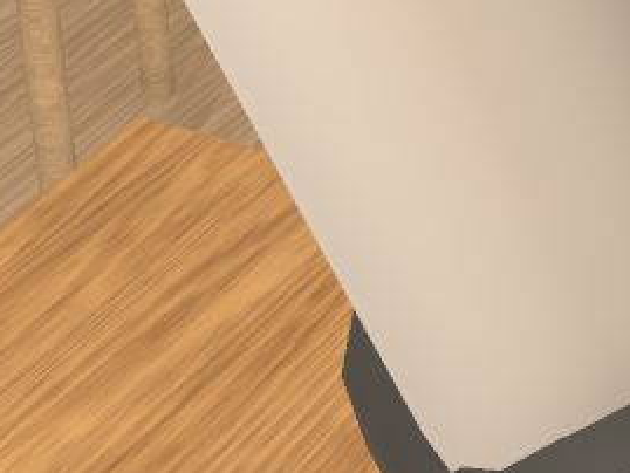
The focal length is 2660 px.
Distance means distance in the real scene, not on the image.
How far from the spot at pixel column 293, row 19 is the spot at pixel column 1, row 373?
0.477 m

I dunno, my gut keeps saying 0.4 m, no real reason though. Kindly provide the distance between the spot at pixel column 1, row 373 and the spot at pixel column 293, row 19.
0.477 m

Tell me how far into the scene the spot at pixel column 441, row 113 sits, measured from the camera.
0.371 m

